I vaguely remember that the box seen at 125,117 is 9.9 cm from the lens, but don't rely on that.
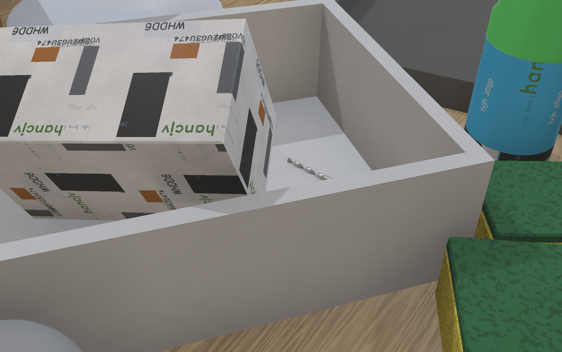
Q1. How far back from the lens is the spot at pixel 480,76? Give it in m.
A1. 0.398 m

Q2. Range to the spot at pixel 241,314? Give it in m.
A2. 0.313 m

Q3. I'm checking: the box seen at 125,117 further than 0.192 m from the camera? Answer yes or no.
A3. Yes

